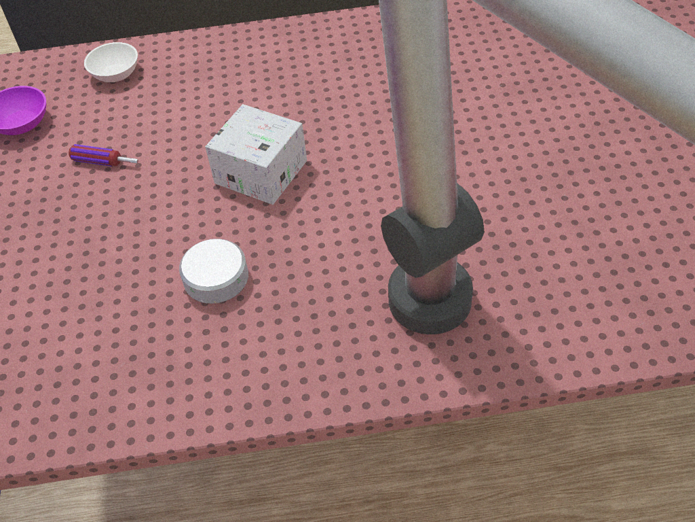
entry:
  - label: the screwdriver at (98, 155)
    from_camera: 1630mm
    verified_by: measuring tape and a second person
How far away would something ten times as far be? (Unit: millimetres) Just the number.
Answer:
16300
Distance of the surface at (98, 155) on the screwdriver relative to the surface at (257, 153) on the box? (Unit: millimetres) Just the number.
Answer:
345
